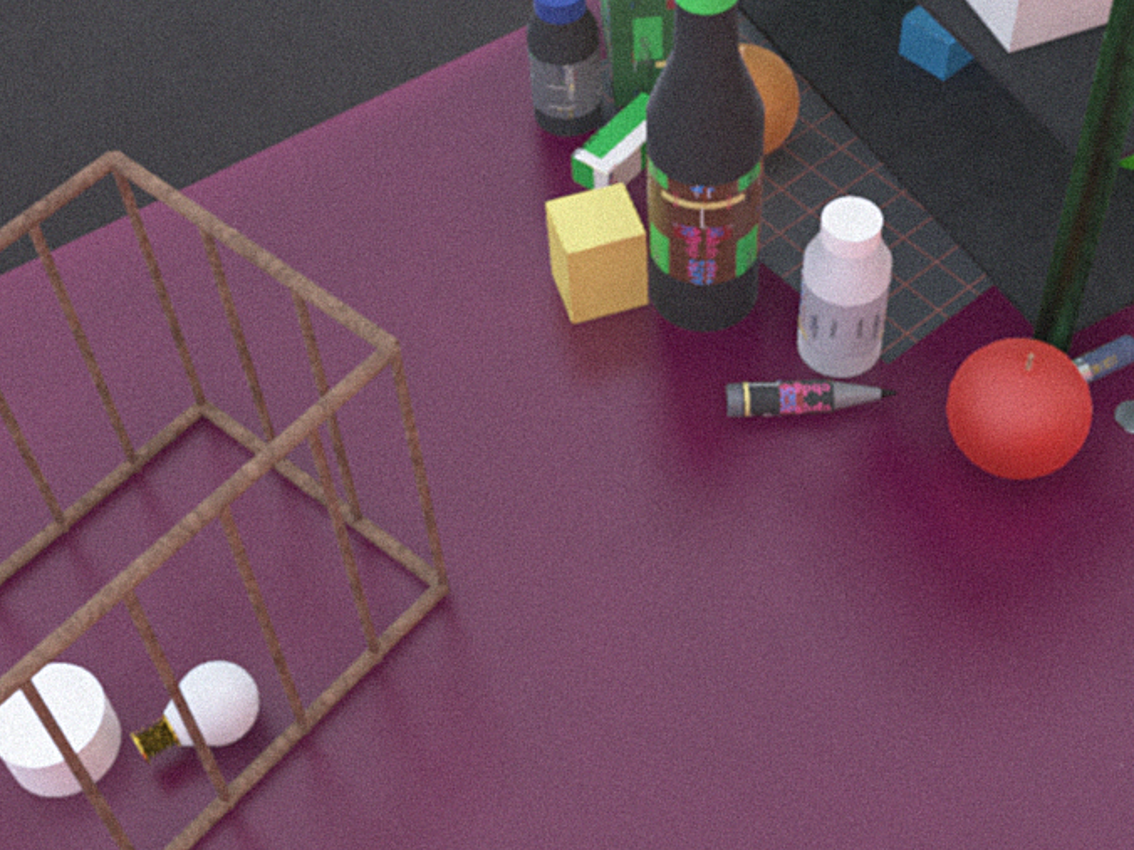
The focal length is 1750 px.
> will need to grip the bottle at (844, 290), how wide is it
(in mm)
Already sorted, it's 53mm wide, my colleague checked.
53mm
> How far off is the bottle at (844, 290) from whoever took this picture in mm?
1060mm
